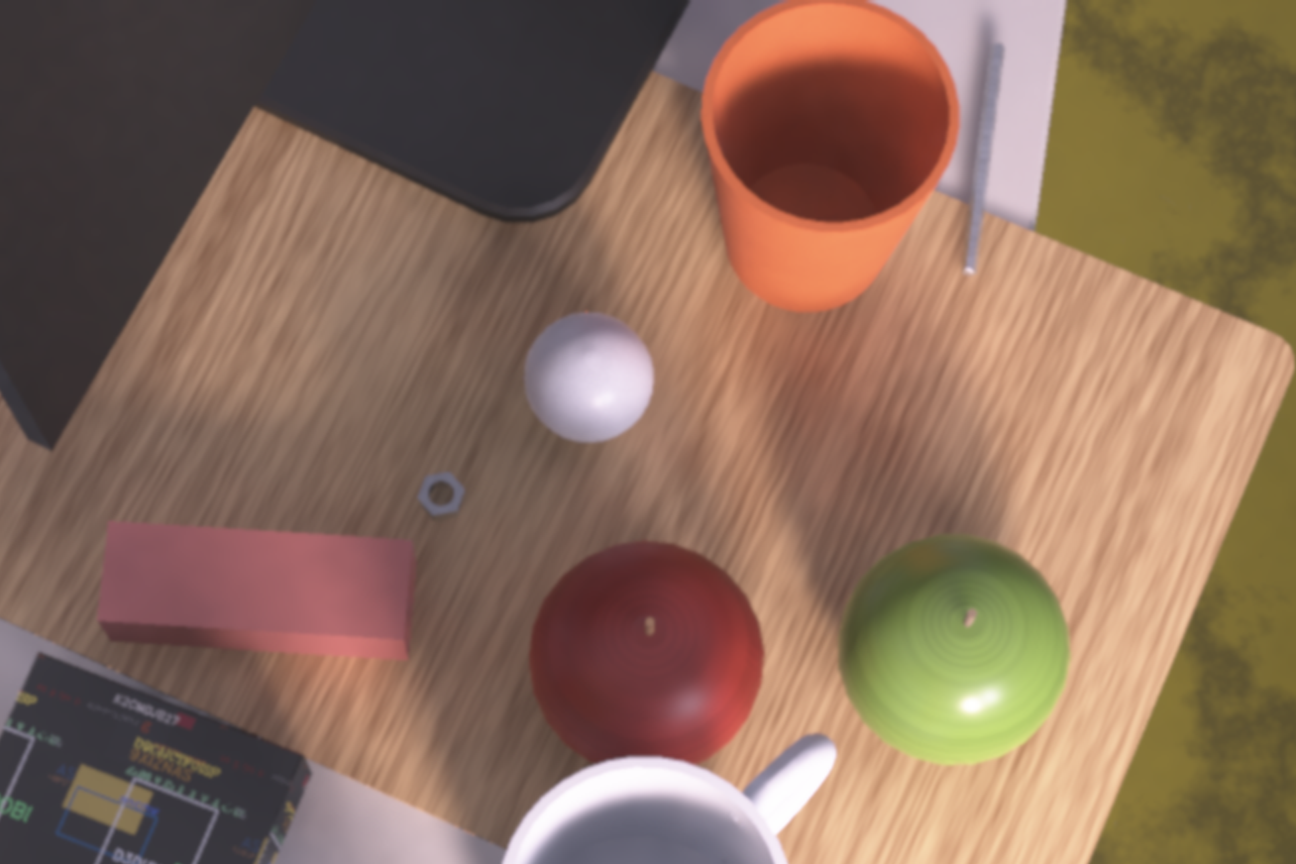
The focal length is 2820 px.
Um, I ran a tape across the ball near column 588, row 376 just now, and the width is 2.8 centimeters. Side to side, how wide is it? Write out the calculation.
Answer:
True size ≈ 2.8 cm (given)
Answer: 2.8 cm
